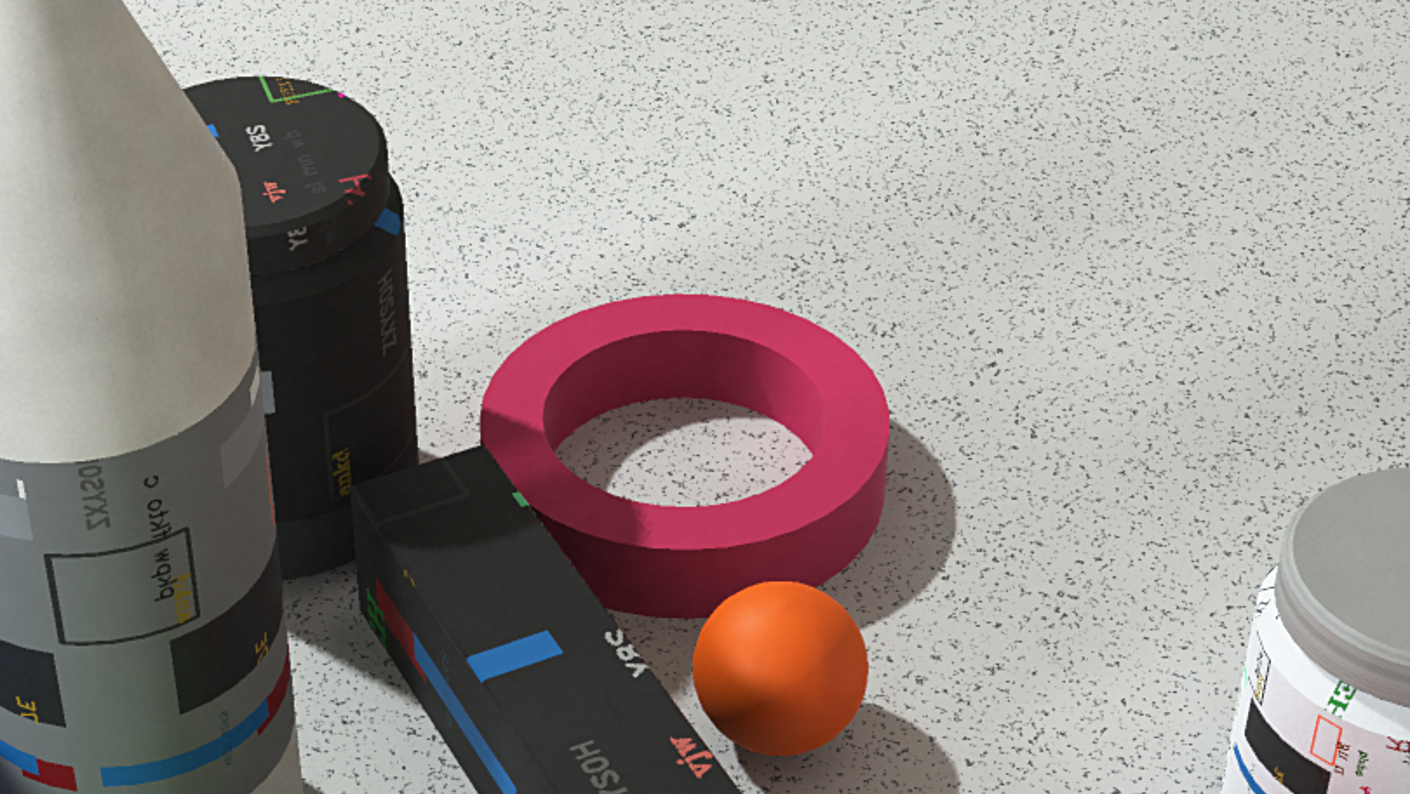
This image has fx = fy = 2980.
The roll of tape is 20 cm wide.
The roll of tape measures 20 cm across.
